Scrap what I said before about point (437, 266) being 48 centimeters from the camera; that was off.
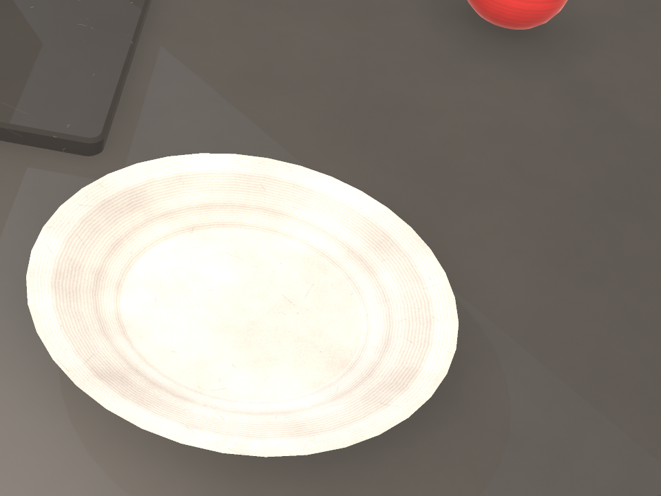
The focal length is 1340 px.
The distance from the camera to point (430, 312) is 62.6 centimeters.
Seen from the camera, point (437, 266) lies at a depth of 64.7 centimeters.
